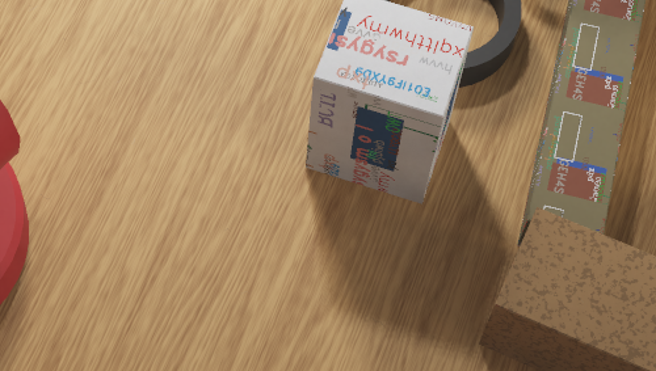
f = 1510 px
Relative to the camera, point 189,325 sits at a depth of 35.2 inches.
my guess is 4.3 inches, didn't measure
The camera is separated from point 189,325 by 35.2 inches.
